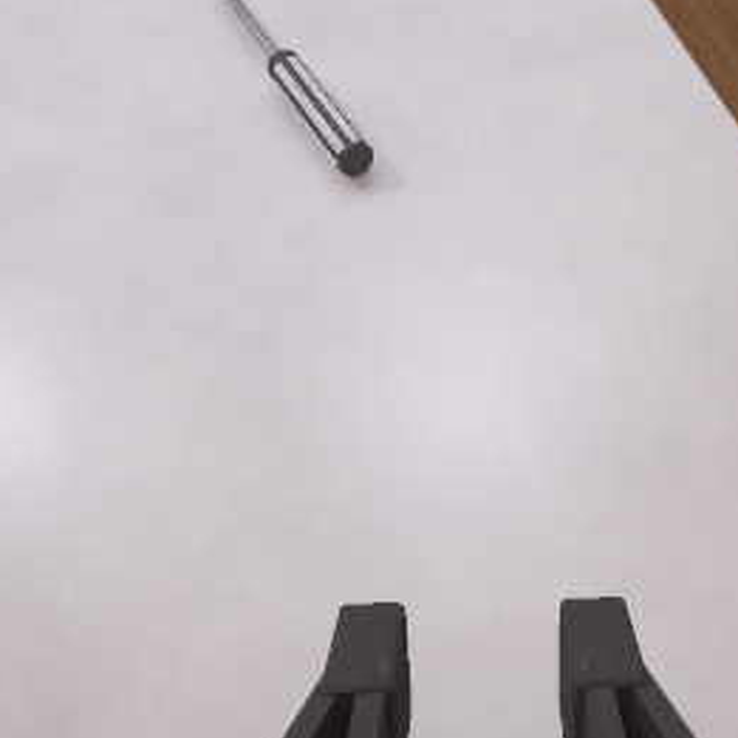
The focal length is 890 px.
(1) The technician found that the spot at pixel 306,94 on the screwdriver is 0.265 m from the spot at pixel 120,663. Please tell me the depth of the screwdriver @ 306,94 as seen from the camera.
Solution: ~0.435 m
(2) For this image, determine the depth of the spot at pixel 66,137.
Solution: ~0.471 m
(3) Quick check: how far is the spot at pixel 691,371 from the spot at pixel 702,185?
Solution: ~0.1 m
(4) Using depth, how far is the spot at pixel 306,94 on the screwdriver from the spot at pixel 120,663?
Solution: 0.265 m
